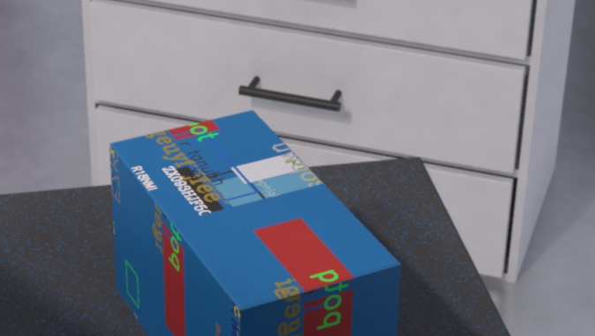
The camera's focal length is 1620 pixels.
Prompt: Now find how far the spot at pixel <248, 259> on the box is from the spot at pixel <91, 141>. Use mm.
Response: Approximately 1365 millimetres.

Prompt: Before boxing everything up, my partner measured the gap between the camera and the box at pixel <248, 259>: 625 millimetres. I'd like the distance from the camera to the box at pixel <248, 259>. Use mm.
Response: 625 millimetres.

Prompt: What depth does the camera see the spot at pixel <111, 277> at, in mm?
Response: Approximately 748 millimetres.

